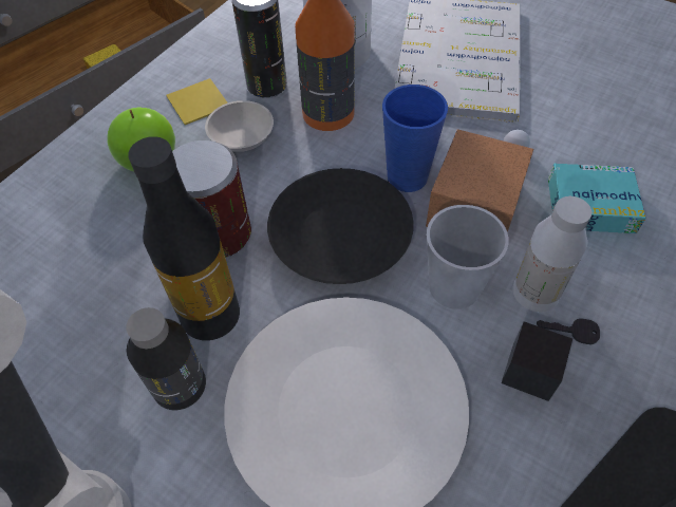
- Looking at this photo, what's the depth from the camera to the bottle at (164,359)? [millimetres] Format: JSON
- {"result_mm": 507}
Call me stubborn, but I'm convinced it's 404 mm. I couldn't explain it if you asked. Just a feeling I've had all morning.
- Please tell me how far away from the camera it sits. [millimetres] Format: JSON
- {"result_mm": 507}
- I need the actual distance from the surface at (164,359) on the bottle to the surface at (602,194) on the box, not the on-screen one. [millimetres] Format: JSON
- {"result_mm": 480}
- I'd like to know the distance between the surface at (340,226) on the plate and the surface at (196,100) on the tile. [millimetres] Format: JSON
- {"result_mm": 278}
